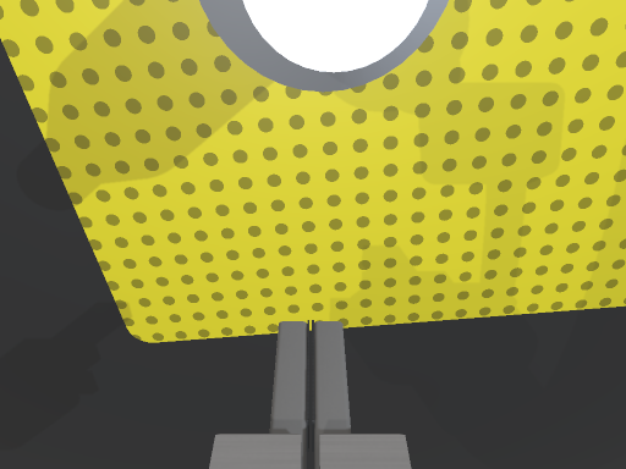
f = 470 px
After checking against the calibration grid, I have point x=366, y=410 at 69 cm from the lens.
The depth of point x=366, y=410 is 69 cm.
